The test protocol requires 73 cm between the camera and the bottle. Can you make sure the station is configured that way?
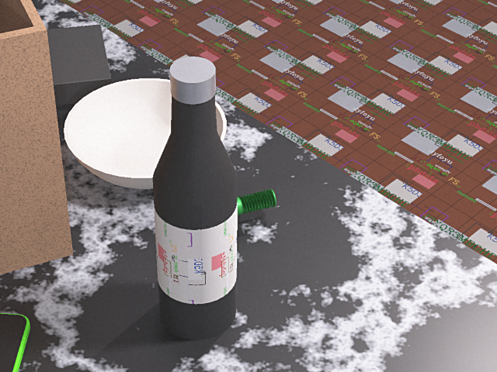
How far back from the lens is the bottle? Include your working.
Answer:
Physical span ≈ 5.8 cm
Edges: (154, 198), (236, 198)
Span in pixels = 236 − 154 = 82 px
Focal length ≈ 1170 px
Depth = focal length × physical span / span in pixels = 1170 × 5.8 / 82 = 82.8 cm
